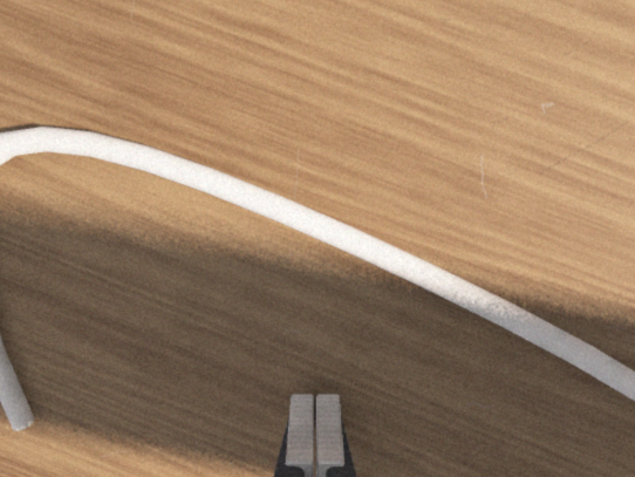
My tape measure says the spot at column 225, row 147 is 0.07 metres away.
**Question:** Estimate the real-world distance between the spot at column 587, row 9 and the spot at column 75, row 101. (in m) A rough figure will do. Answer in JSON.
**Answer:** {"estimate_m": 0.09}

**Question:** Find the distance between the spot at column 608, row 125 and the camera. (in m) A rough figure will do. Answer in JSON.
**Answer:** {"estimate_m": 0.06}

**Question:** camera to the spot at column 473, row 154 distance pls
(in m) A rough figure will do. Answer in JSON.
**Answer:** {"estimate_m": 0.06}

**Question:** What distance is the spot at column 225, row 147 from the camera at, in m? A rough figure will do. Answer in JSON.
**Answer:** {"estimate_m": 0.07}

